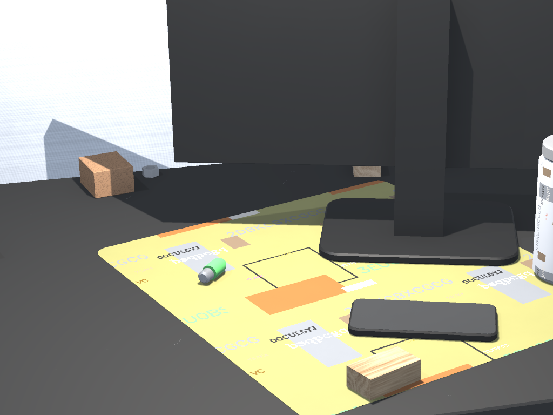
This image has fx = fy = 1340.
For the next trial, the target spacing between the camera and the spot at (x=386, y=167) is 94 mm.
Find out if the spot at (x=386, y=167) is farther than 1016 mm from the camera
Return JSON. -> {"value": true}
